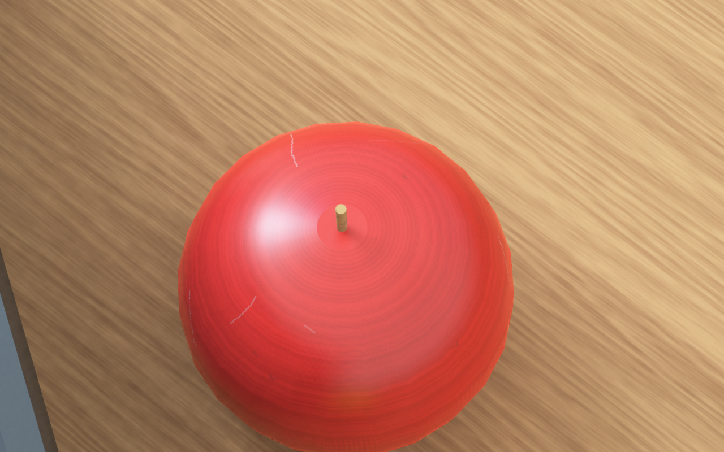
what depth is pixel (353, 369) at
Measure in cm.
About 64.8 centimeters.
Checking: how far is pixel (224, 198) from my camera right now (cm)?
About 66.6 centimeters.
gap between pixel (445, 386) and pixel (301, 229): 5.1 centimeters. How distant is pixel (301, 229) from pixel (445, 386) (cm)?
5.1 centimeters.
